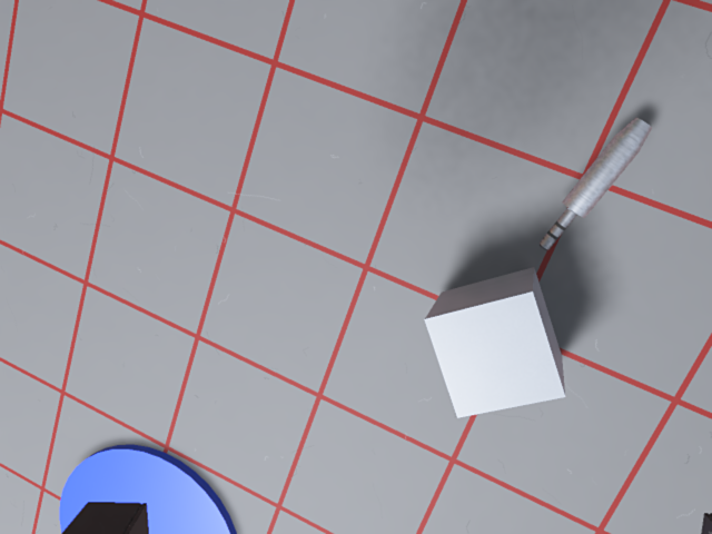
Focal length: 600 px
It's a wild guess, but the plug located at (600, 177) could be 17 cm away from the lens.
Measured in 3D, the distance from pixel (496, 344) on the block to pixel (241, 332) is 9.9 cm.
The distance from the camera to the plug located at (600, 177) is 16.9 cm.
